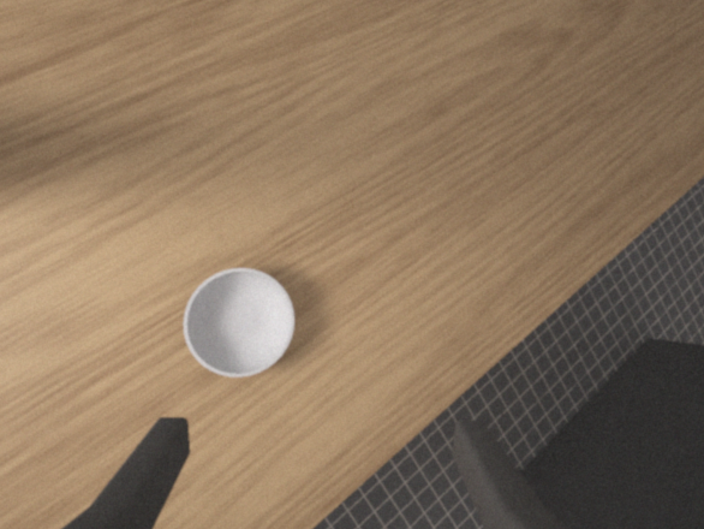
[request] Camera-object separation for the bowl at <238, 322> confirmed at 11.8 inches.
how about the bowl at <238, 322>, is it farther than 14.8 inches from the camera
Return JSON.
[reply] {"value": false}
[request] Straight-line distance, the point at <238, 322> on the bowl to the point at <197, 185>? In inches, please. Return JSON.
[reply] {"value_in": 4.2}
